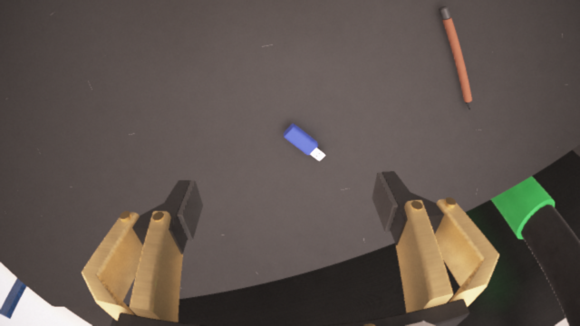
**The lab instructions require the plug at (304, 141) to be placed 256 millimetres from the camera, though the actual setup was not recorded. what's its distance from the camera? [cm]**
In camera coordinates, the plug at (304, 141) has a depth of 22.6 cm.

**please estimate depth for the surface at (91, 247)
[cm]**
The surface at (91, 247) has a depth from the camera of 35.3 cm.

